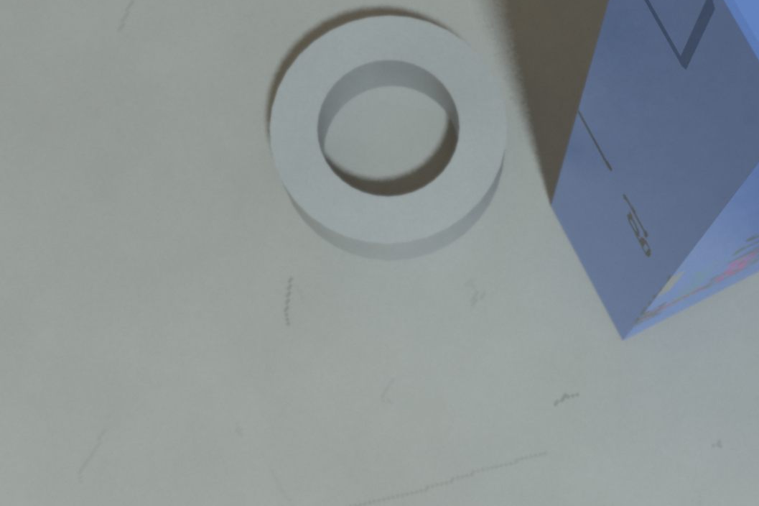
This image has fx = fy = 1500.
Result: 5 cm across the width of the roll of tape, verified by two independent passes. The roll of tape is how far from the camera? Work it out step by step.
True span = 5.0 cm (your figure)
Opposite edges: (270, 138), (505, 138)
Span in pixels = 505 - 270 = 235 px
Distance from the camera = focal length × true span / span in pixels = 1500 × 5.0 / 235 = 31.9 cm
